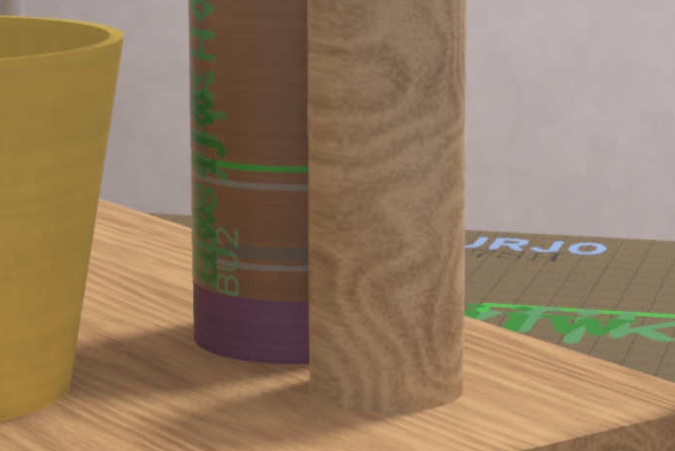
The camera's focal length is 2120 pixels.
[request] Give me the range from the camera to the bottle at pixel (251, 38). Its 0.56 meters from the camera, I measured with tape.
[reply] You said it's 0.56 meters.
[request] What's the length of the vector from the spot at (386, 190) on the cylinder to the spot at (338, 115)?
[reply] 0.022 meters
